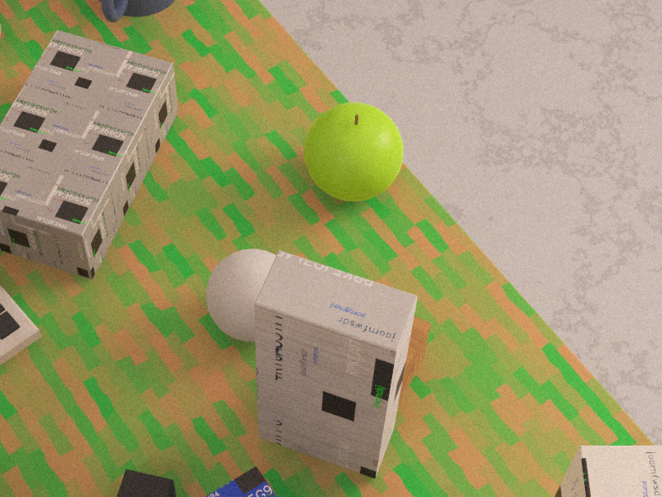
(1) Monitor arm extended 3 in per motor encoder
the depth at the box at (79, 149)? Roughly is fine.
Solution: ~38 in
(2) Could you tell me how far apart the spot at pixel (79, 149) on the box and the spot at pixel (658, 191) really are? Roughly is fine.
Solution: ~49 in
